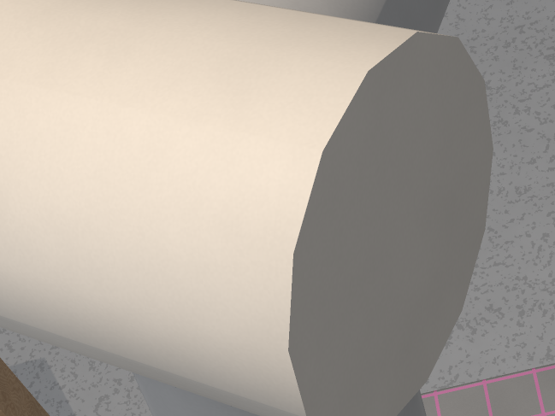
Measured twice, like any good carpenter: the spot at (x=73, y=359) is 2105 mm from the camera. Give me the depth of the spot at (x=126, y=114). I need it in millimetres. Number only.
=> 285
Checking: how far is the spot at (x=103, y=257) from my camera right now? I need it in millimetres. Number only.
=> 288
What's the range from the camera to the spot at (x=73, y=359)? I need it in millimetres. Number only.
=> 2105
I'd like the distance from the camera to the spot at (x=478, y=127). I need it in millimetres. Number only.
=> 319
